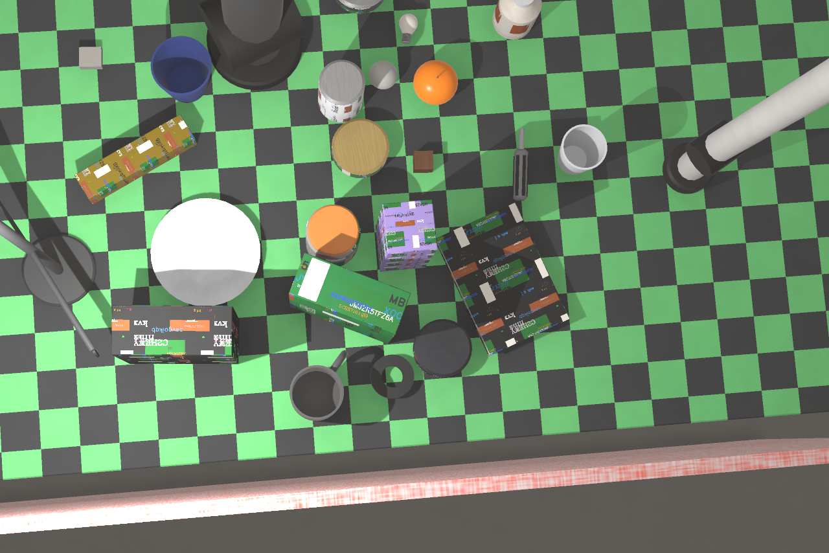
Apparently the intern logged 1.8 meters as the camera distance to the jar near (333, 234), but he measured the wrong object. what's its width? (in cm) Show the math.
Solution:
Distance from the camera ≈ 209.0 cm
Endpoints: (307, 223), (358, 242)
Size in the image = √((358 - 307)² + (242 - 223)²) = 54 px
Focal length ≈ 1490 px
Real size = distance from the camera · size in the image / focal length = 209.0 · 54 / 1490 = 7.6 cm
